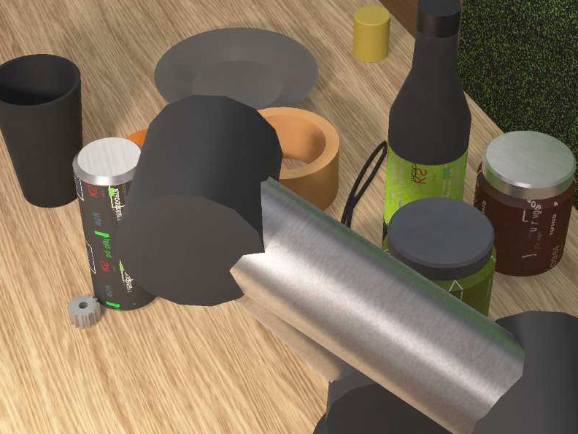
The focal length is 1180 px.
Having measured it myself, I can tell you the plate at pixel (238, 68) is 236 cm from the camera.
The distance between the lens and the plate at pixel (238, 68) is 236 cm.
